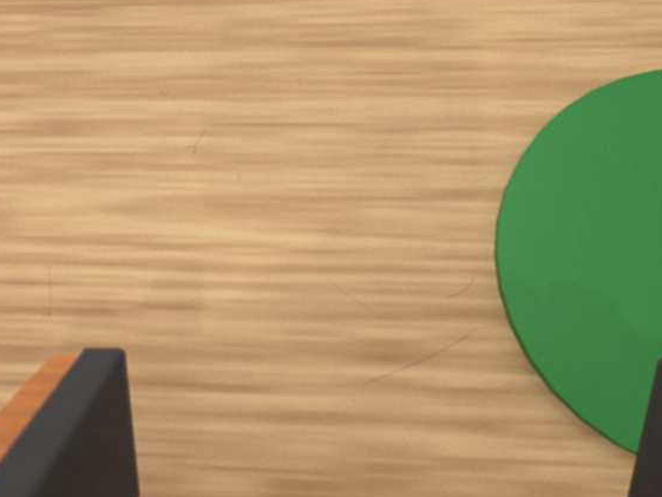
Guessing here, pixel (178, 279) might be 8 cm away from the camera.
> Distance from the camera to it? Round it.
15 cm
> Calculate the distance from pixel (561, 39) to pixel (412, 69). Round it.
4 cm
